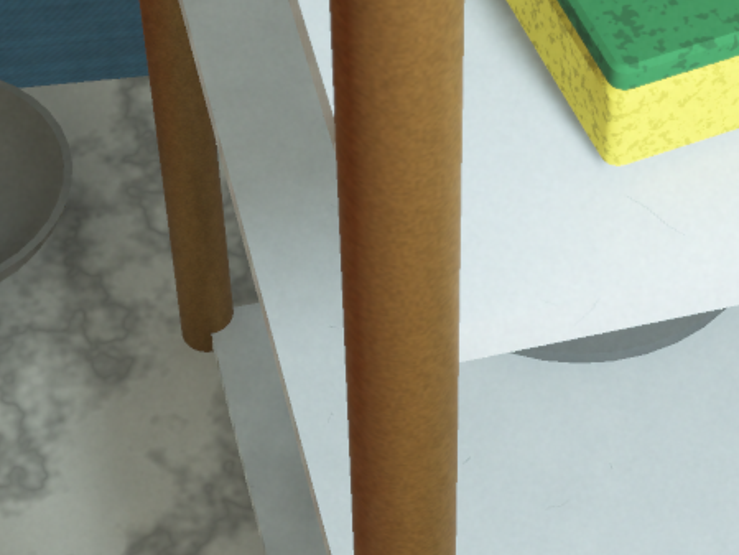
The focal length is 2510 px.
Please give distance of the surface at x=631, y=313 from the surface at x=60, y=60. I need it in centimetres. About 95.2 cm.
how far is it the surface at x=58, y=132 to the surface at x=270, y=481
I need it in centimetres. I get 15.8 cm.
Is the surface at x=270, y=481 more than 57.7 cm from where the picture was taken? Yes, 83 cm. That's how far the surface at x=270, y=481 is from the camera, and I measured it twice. Yes.
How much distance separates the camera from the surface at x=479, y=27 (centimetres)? That's 44.8 cm.
